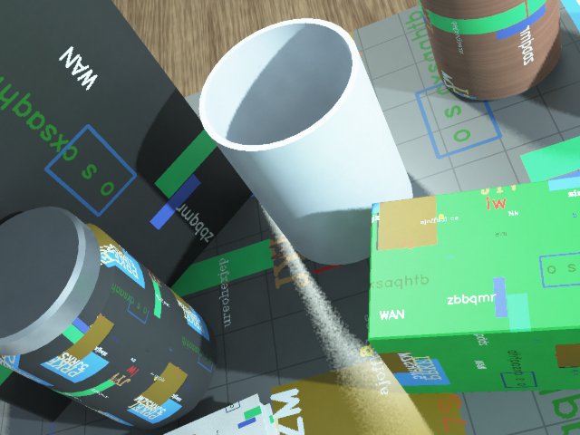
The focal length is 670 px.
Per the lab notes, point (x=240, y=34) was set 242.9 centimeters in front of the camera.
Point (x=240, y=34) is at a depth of 242.9 centimeters.
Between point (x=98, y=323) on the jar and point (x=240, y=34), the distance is 217.3 centimeters.
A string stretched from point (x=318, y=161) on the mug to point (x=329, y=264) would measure 12.5 centimeters.
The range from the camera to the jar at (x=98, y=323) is 38.1 centimeters.
